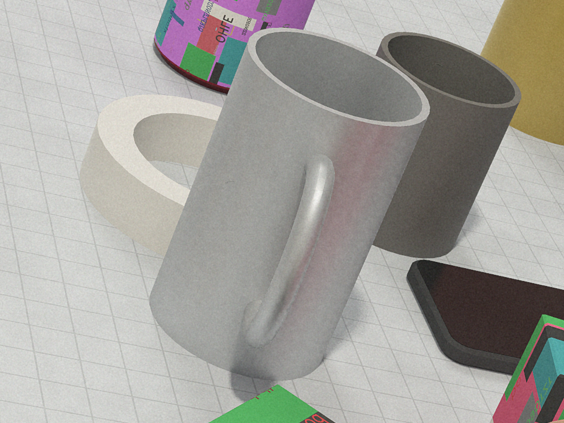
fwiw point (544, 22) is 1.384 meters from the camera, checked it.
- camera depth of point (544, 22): 1.384 meters
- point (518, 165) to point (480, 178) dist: 0.182 meters
